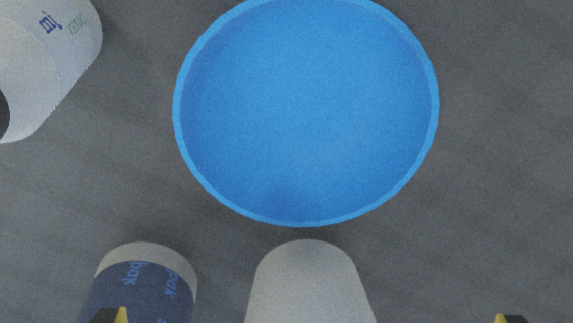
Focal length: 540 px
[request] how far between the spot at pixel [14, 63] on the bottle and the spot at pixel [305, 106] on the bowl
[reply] ~12.5 cm
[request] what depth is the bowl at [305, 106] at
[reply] ~24.8 cm
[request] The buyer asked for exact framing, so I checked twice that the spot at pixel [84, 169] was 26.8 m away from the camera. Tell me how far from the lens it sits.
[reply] That 26.8 m doesn't fit this picture. I'd estimate 26.8 cm.
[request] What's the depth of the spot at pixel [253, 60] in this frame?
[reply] ~23.6 cm
